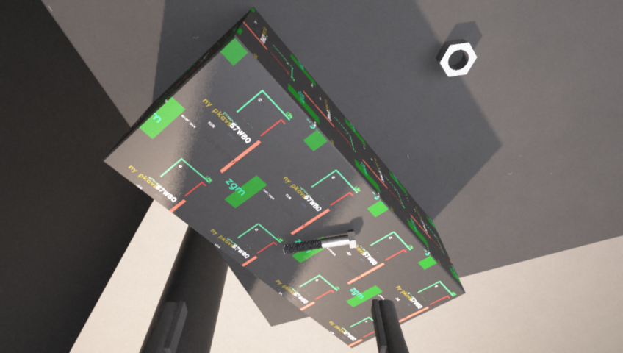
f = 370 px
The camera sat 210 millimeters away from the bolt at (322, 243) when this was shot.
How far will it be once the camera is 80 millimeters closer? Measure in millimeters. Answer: 130 millimeters.
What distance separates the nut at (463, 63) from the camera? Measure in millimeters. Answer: About 233 millimeters.
